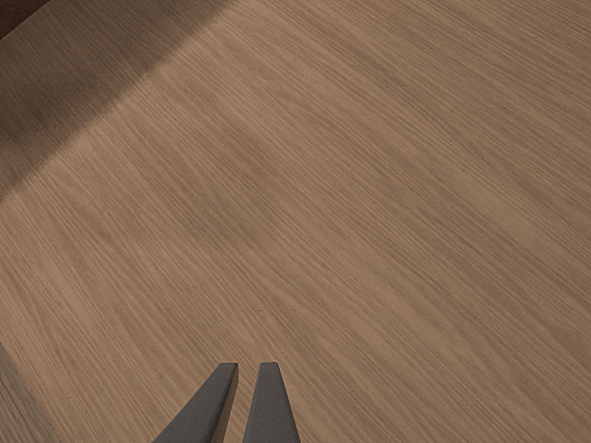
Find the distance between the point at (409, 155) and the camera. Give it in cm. 27.1 cm
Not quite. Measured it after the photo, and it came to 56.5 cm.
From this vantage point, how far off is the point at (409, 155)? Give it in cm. 56.5 cm
